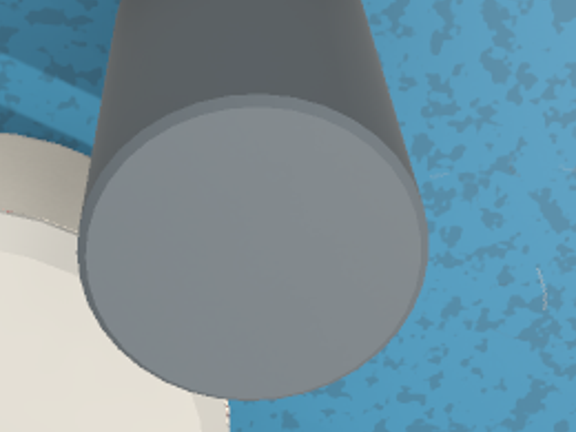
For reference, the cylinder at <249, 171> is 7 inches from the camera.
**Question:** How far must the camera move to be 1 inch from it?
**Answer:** 6 inches.

